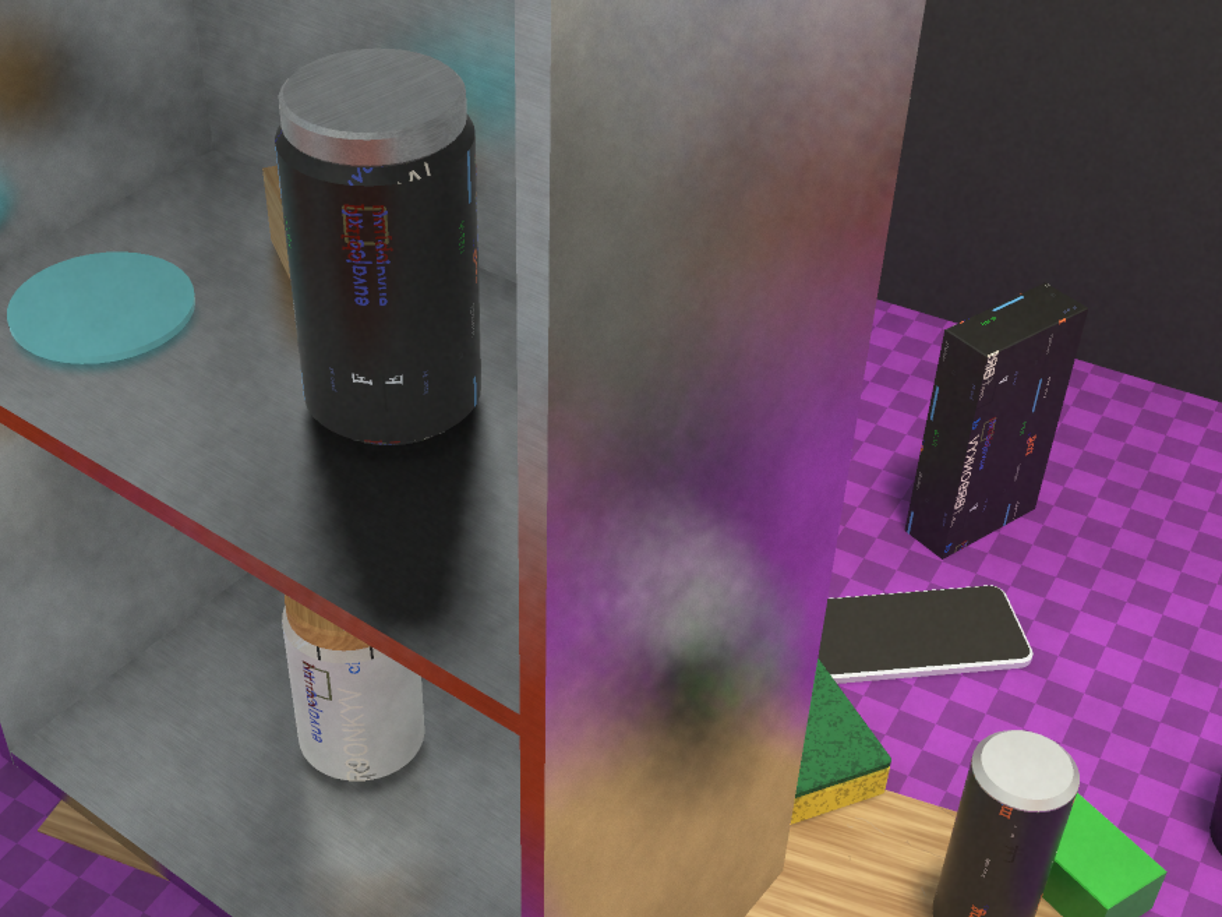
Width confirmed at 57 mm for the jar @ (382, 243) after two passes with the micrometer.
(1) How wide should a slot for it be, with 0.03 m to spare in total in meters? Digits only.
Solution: 0.087
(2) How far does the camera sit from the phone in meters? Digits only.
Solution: 0.799
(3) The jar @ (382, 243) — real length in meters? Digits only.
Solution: 0.121
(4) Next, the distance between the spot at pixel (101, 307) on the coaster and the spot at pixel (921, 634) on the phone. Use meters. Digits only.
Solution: 0.415
